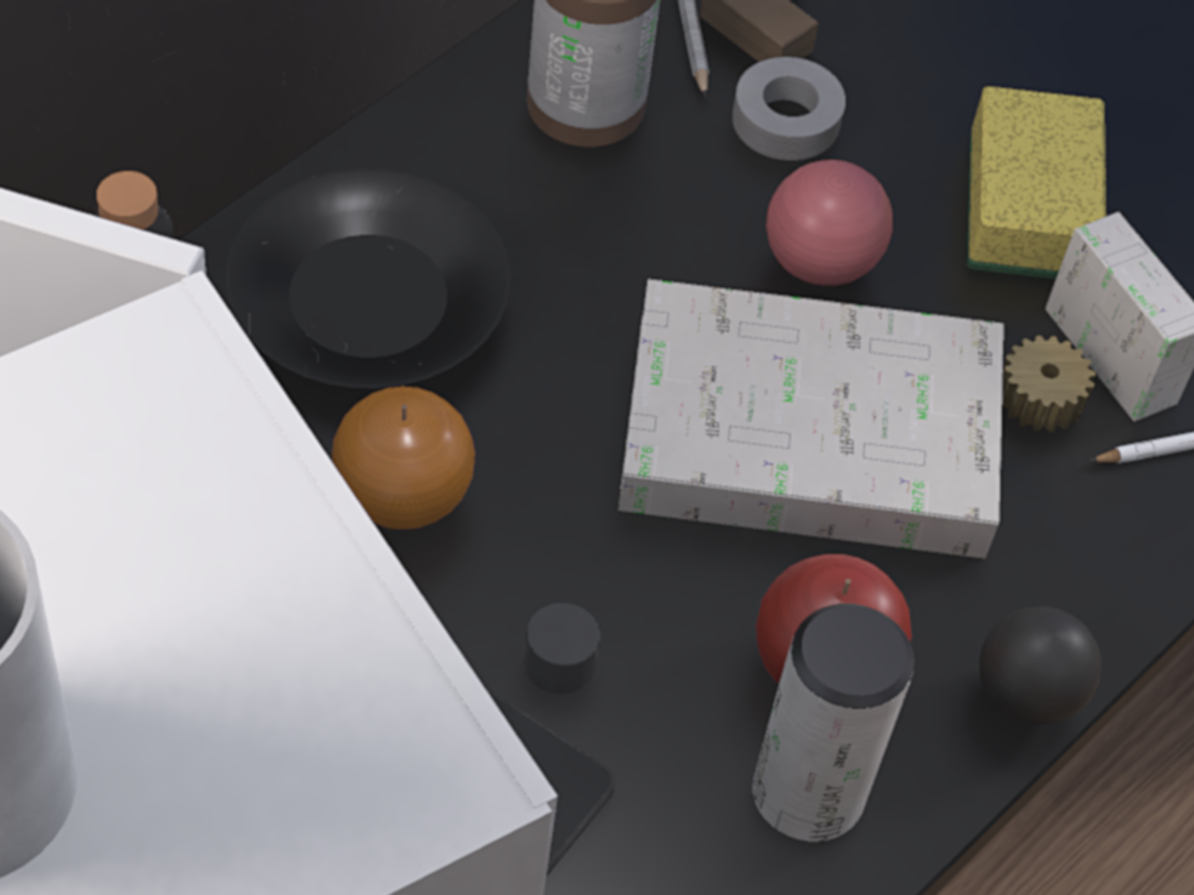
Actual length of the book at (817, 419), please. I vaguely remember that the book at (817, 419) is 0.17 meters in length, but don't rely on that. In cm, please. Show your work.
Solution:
Distance ≈ 125.2 cm
Endpoints: (634, 396), (1000, 441)
Size in the image = √((1000 - 634)² + (441 - 396)²) = 369 px
Focal length ≈ 2460 px
True size = distance · size in the image / focal length = 125.2 · 369 / 2460 = 18.8 cm
